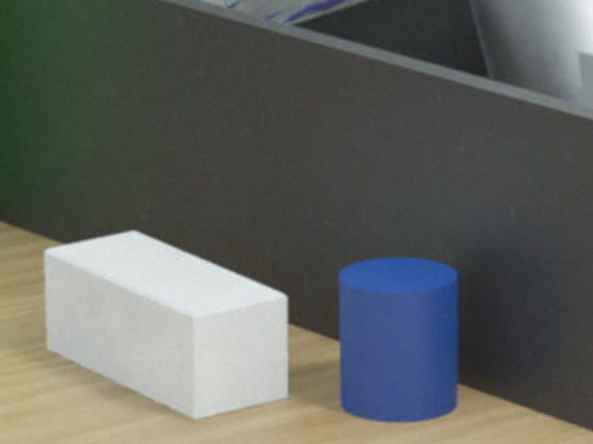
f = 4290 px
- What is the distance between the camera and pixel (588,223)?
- Approx. 1.57 m
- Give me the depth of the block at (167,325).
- Approx. 1.61 m
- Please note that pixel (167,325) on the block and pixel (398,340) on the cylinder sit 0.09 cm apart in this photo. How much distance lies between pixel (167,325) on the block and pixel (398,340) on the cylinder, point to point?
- Roughly 0.09 m. The 0.09 cm figure must have the wrong number or unit.
